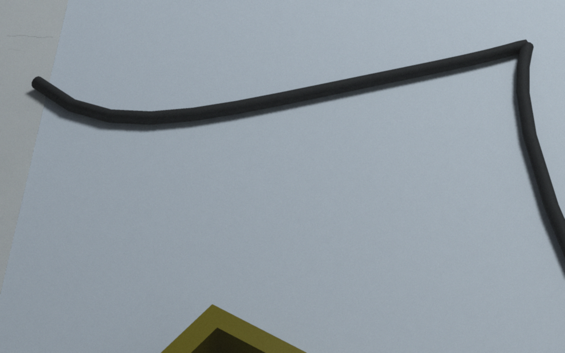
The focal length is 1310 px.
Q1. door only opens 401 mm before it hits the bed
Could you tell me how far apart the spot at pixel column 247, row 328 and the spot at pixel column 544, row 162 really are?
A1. 140 mm

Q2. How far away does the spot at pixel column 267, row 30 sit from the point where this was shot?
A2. 531 mm

